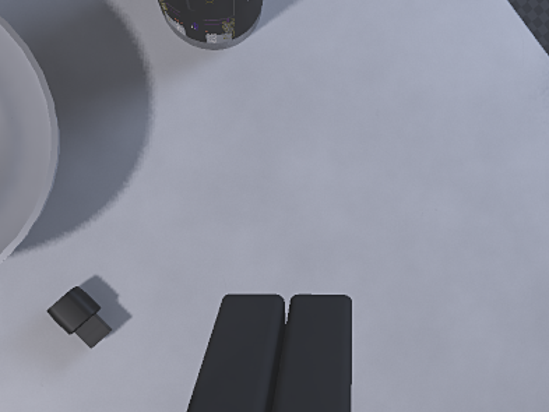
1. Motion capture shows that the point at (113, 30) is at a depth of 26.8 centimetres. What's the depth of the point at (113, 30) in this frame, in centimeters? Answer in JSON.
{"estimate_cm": 26.8}
